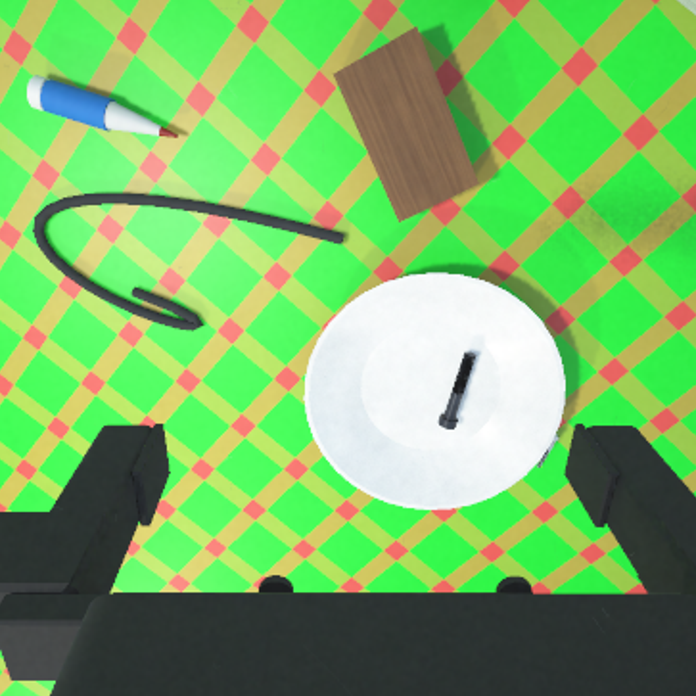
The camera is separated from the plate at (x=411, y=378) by 15.9 inches.
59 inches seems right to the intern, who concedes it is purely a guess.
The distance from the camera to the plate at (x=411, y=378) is 15.9 inches.
